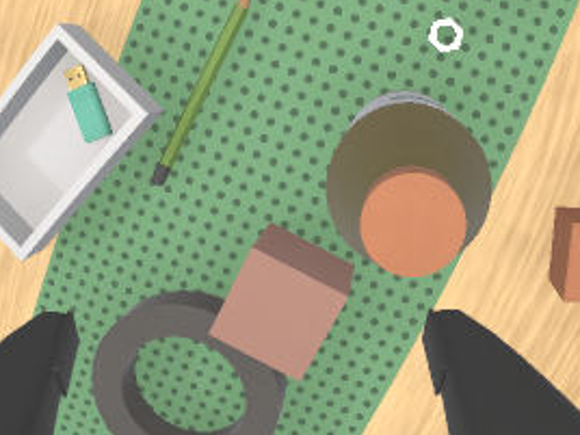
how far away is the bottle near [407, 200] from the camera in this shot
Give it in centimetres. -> 19
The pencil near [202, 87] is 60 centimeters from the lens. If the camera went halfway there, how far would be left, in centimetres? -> 30
